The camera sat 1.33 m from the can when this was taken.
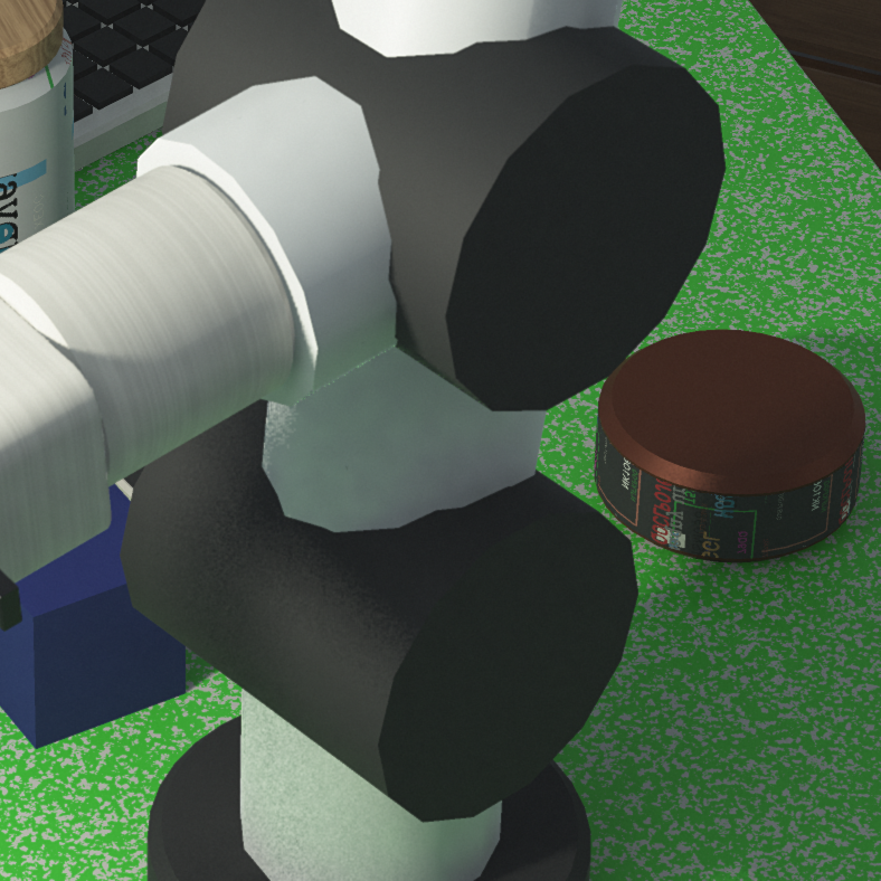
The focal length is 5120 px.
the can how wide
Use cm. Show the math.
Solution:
Depth = 133.0 cm (from the question)
Opposite edges: (597, 437), (862, 454)
Size in pixels = √((862 − 597)² + (454 − 437)²) = 266 px
Real size = depth × size in pixels / focal length = 133.0 × 266 / 5120 = 6.9 cm
